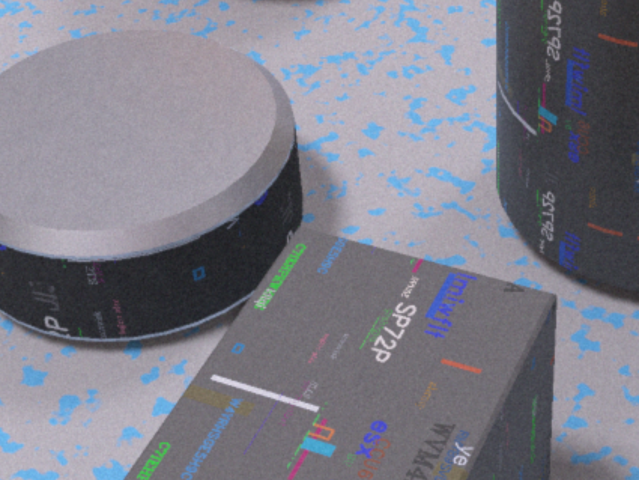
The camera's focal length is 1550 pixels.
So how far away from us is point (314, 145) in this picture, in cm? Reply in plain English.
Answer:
The distance between the lens and point (314, 145) is 41.5 cm.
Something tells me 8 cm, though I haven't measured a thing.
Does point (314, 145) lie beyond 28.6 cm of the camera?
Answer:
yes
